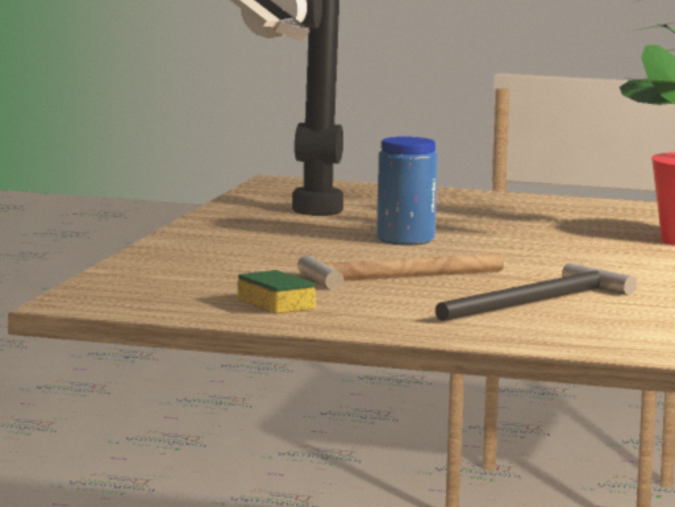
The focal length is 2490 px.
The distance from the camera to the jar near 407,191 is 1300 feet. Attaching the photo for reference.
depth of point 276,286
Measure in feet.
About 10.6 feet
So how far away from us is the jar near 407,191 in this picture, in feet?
1300 feet can't be right. It looks like about 12 feet.
